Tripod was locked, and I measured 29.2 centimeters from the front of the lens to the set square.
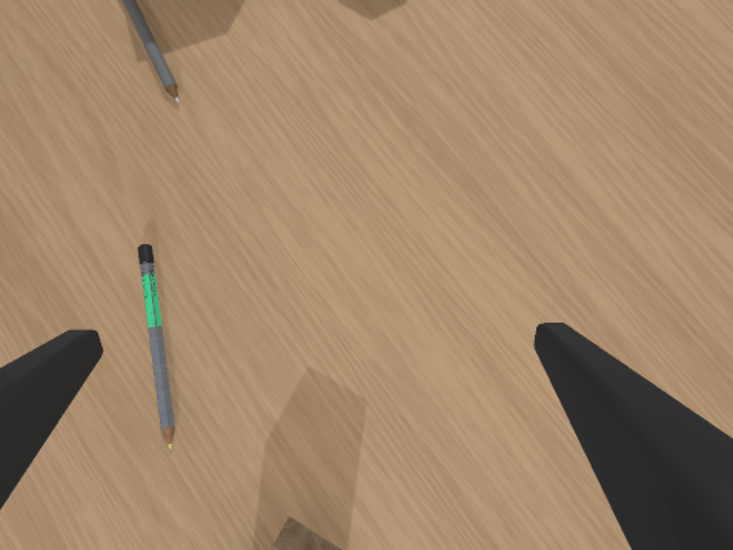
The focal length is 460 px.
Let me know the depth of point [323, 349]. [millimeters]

About 236 mm.

